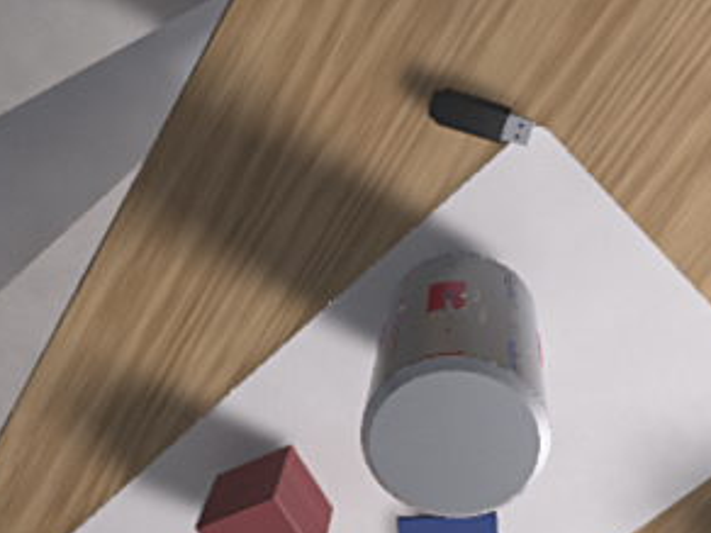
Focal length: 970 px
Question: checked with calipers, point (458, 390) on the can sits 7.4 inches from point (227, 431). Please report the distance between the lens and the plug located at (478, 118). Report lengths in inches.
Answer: 16.7 inches.

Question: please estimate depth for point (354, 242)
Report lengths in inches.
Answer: 18.4 inches.

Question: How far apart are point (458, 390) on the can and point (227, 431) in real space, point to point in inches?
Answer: 7.4 inches.

